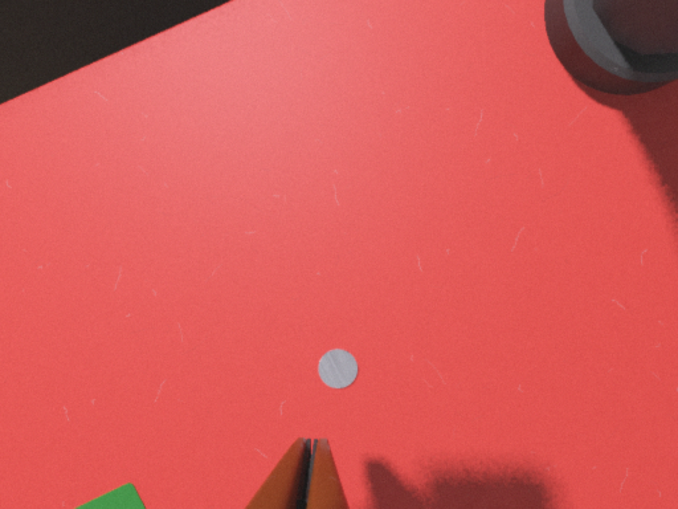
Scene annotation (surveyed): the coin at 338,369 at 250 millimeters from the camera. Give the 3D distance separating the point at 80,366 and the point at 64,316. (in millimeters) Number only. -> 36
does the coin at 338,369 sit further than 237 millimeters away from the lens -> yep
